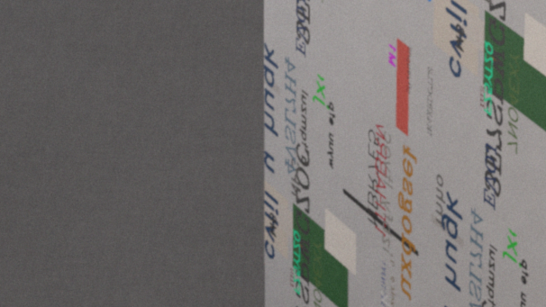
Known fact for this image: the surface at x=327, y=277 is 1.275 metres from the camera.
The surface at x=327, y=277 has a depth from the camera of 1.275 metres.
